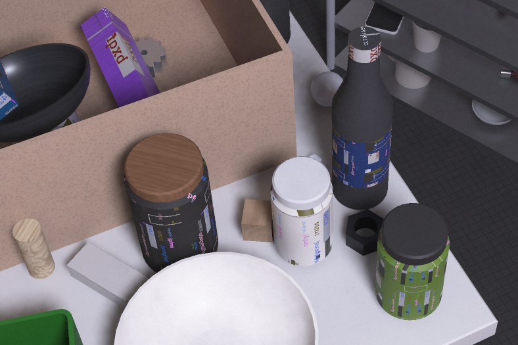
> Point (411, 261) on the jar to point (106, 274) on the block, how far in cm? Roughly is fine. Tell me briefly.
Roughly 31 centimetres in a straight line.
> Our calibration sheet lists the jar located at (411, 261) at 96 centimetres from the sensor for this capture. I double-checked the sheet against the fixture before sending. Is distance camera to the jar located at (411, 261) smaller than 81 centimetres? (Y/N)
N.
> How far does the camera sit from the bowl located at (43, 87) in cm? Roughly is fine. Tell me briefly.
It's 113 centimetres away.
